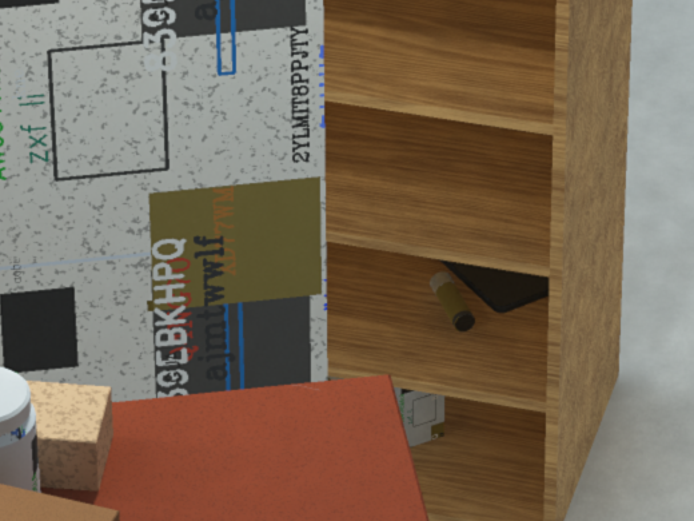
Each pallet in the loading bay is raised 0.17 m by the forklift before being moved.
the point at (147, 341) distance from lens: 3.5 m.
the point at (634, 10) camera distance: 5.1 m.
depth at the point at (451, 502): 4.4 m.
